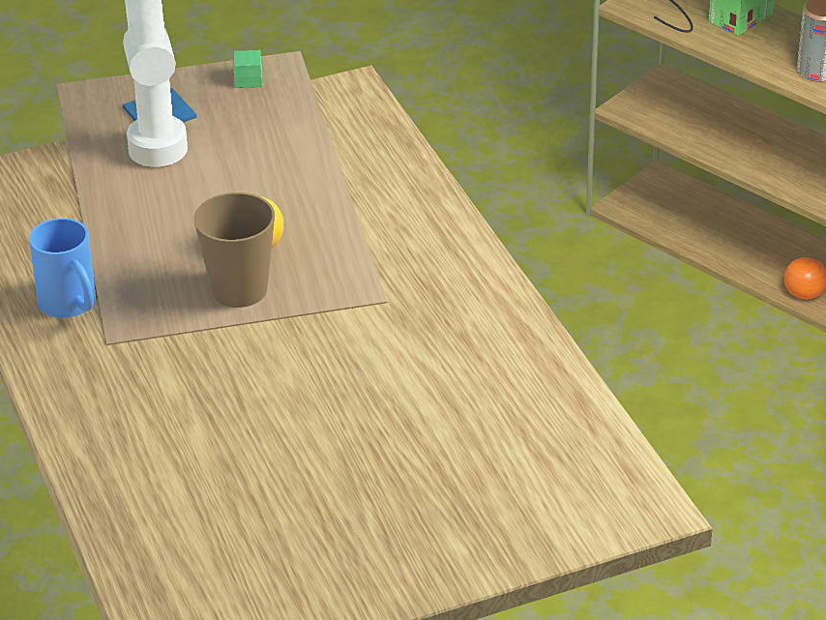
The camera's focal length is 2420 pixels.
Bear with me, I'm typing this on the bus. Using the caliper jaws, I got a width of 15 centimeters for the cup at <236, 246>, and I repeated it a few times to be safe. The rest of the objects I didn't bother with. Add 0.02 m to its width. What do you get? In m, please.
0.17
